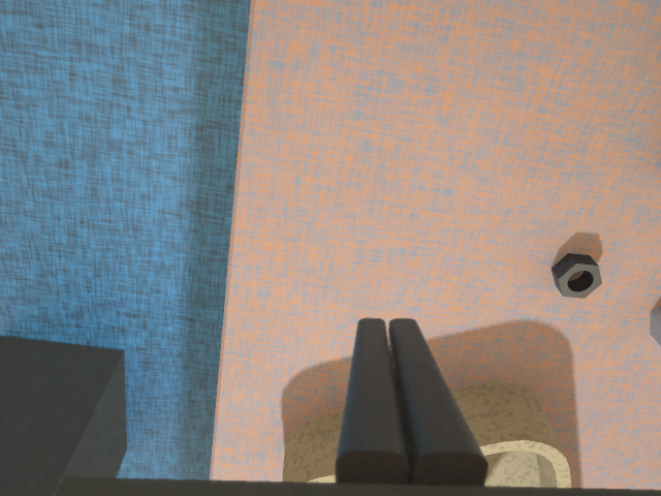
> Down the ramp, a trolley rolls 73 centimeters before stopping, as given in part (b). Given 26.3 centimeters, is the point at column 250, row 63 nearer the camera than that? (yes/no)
Yes.
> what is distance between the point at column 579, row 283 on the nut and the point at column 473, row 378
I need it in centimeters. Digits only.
8.1
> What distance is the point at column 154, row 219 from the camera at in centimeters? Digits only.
127
